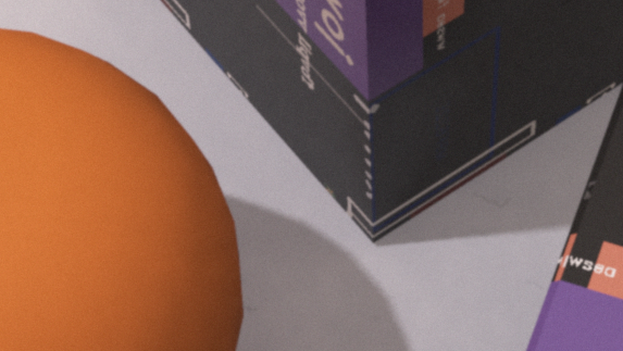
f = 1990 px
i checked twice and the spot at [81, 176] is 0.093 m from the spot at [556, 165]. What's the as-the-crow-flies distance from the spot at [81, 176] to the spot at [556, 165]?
It's 0.093 m.
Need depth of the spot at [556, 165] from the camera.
The depth is 0.297 m.
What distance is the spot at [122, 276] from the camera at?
The camera is 0.227 m from the spot at [122, 276].
